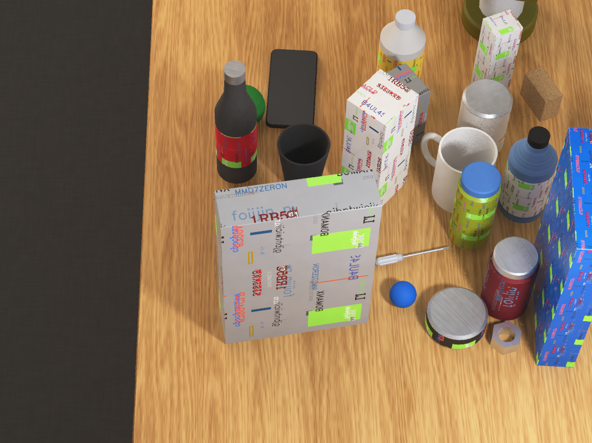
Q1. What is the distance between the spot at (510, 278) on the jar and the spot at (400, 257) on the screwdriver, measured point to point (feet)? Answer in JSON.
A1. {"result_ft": 0.6}

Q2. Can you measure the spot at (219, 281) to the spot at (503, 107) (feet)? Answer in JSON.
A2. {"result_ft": 1.6}

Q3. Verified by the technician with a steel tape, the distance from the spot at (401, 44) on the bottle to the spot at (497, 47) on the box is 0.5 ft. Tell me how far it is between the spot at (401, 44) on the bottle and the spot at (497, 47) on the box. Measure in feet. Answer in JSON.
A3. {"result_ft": 0.5}

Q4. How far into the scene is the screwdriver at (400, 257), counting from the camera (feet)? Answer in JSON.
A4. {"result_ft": 7.2}

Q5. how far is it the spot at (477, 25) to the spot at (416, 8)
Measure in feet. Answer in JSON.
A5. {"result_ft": 0.4}

